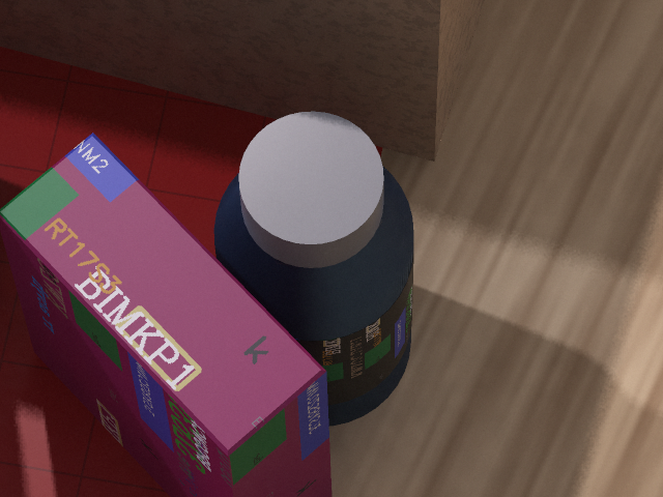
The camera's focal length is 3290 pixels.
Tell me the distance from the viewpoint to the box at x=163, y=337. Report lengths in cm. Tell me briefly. Measured from the camera, the box at x=163, y=337 is 67.9 cm away.
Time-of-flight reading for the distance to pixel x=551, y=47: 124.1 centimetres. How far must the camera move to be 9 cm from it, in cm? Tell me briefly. That would be 115.1 cm.
